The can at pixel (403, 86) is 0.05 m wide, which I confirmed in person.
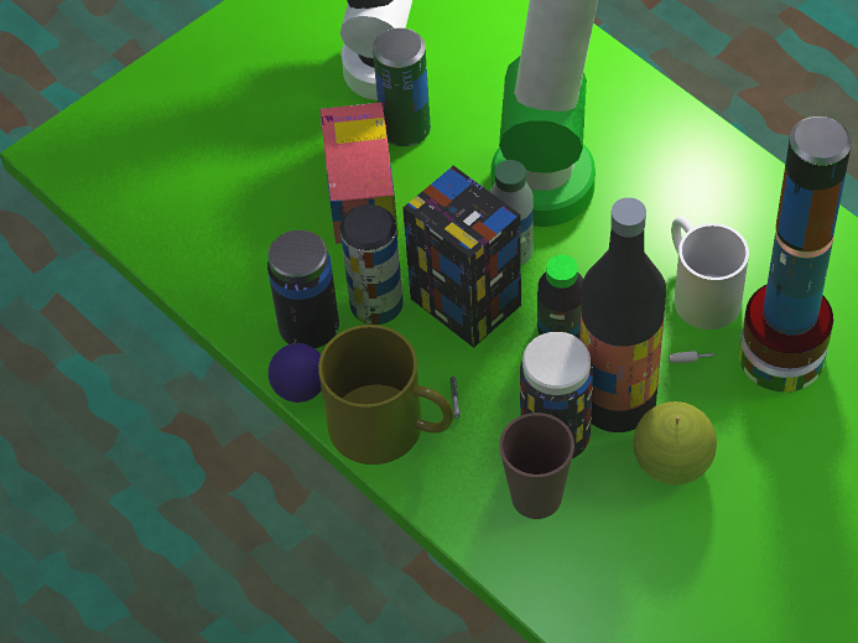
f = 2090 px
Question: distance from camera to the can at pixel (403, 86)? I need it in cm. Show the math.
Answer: Physical size = 5.0 cm (as stated)
Edges: (376, 89), (427, 85)
Size in the image = sqrt((427 - 376)**2 + (89 - 85)**2) = 51 px
Distance from the camera = focal length * physical size / size in the image = 2090 * 5.0 / 51 = 204.9 cm
